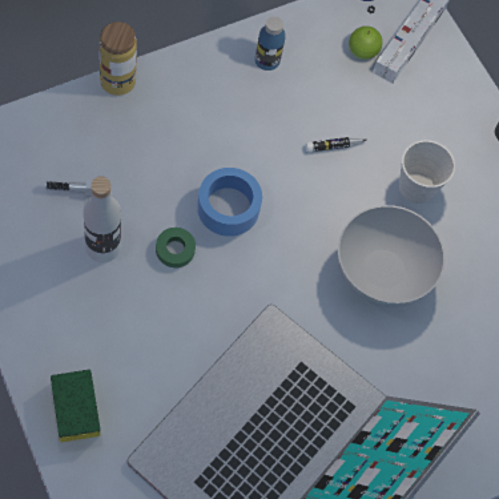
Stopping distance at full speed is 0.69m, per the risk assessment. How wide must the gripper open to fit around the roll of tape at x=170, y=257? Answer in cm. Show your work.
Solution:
Depth ≈ 203.2 cm
Edges: (156, 247), (194, 247)
Size in the image = 194 - 156 = 38 px
Focal length ≈ 1220 px
Real size = depth · size in the image / focal length = 203.2 · 38 / 1220 = 6.3 cm
